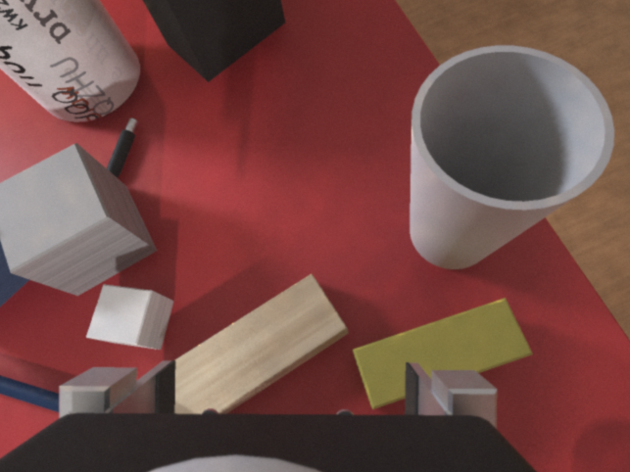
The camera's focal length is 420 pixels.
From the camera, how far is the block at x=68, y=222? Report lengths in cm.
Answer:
21.1 centimeters
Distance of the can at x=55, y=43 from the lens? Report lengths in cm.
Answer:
24 centimeters
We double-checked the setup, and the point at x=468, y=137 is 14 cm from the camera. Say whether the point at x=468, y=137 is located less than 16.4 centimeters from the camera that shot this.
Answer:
yes
